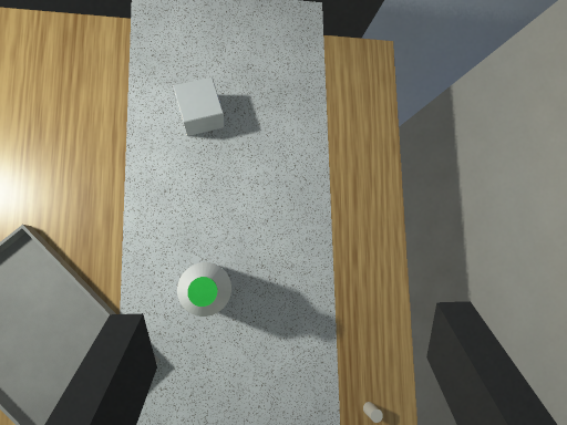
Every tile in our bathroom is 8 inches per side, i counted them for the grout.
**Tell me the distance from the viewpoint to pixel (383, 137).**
23.4 inches.

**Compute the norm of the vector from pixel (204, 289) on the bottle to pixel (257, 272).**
6.3 inches.

